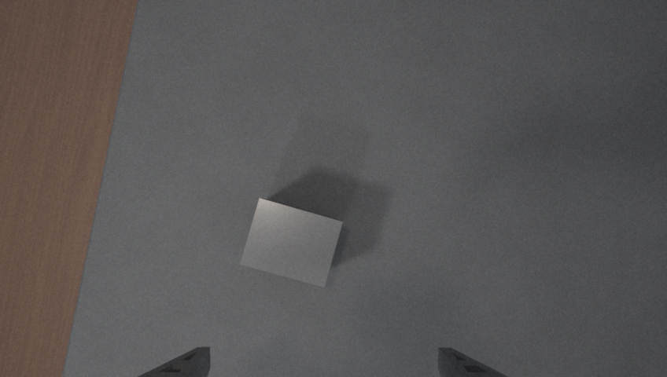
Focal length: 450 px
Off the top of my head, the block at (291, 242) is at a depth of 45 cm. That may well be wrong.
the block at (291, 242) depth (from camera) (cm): 29.7
